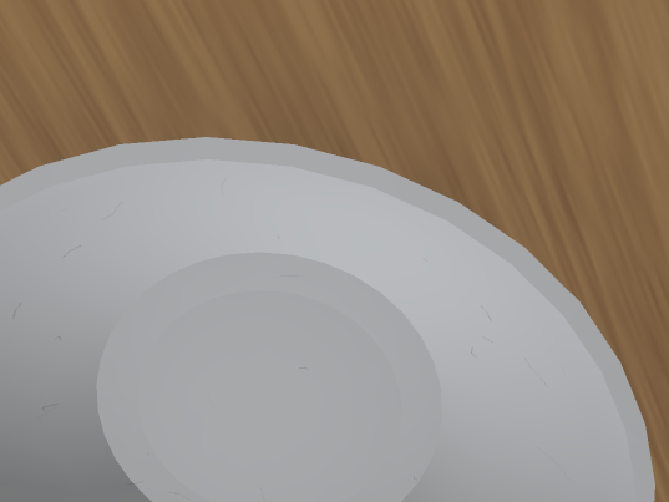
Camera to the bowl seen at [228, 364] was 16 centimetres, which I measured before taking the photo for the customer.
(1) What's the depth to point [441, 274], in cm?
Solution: 13.6 centimetres.
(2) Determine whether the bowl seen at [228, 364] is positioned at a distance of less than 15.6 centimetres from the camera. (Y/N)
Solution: N.
